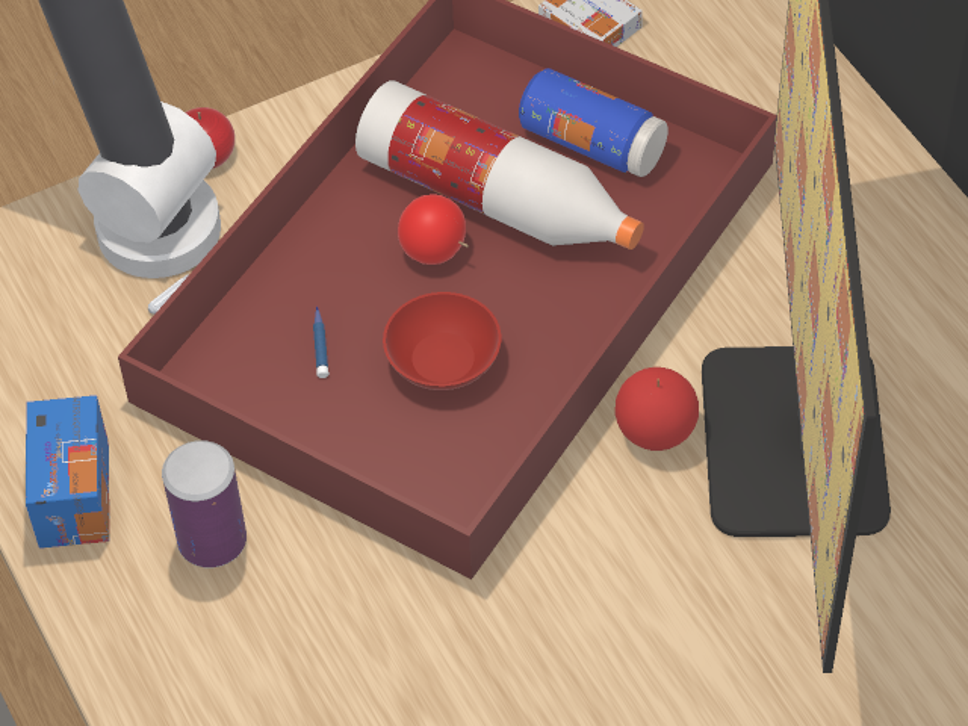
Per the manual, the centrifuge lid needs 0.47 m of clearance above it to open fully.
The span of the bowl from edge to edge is 0.12 m.
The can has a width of 0.06 m.
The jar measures 0.07 m across.
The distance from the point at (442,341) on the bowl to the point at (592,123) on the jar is 0.29 m.
